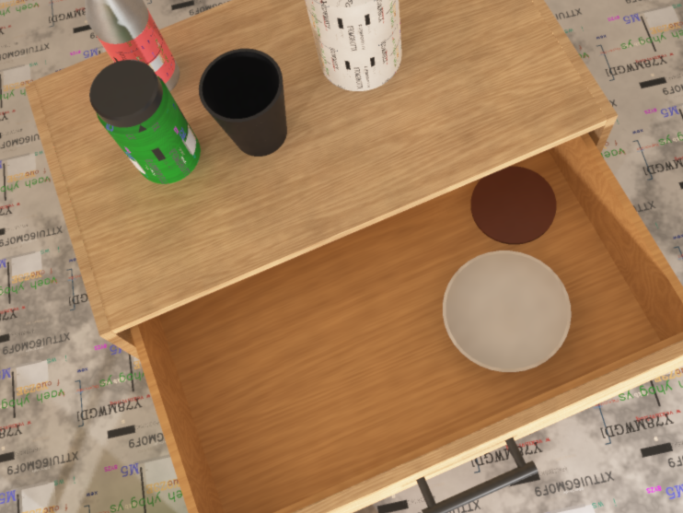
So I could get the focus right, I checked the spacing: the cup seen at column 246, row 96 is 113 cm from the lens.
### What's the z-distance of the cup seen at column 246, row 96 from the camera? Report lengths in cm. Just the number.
113

